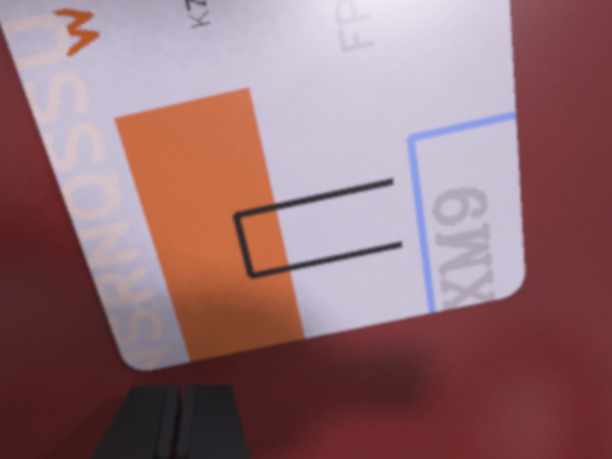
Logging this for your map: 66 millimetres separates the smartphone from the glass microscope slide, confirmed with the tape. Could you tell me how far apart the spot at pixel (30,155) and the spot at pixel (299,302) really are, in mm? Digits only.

38

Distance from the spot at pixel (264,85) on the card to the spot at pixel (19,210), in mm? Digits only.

33

